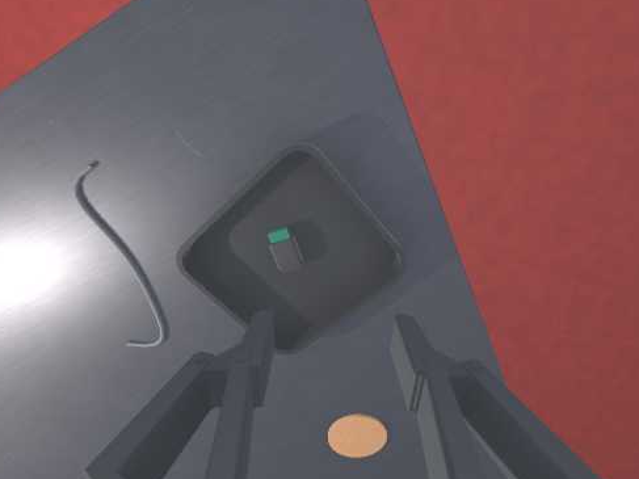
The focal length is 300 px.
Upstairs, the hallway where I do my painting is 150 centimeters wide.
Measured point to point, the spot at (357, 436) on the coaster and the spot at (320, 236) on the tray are 31.8 centimeters apart.
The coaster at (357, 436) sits 44.1 centimeters from the camera.
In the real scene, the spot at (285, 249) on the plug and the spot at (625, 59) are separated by 150.6 centimeters, point to point.
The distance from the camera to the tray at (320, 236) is 32.9 centimeters.
